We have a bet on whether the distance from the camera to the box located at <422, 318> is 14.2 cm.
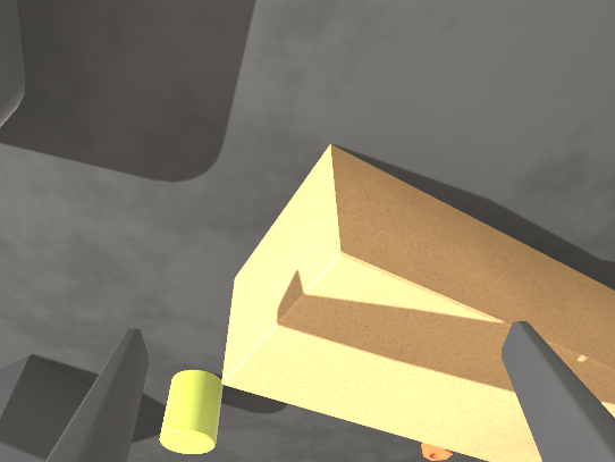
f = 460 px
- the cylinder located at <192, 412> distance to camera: 26.9 cm
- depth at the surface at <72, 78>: 16.3 cm
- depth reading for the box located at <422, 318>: 15.9 cm
